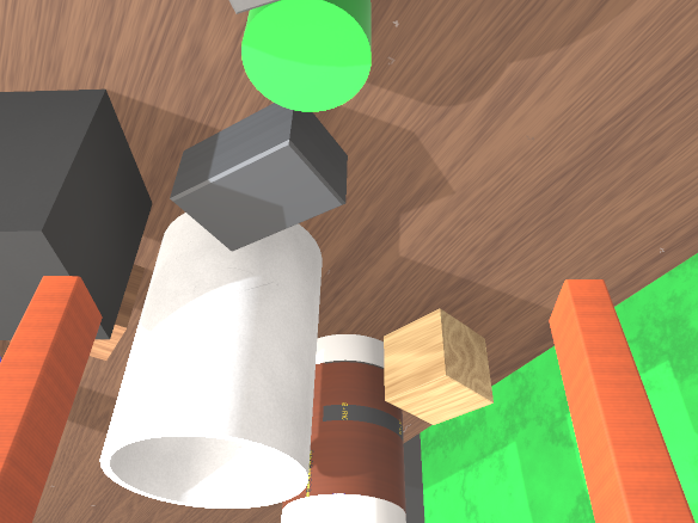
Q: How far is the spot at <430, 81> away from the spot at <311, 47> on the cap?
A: 5.2 centimetres
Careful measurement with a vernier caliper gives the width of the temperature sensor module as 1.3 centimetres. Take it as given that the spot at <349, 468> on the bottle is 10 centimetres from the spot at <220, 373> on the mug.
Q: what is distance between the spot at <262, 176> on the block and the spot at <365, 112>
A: 4.1 centimetres
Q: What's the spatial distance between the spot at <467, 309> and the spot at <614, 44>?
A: 14.1 centimetres
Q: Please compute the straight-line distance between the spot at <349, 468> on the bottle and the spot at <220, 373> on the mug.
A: 10 centimetres
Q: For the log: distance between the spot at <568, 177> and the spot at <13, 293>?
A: 18.8 centimetres
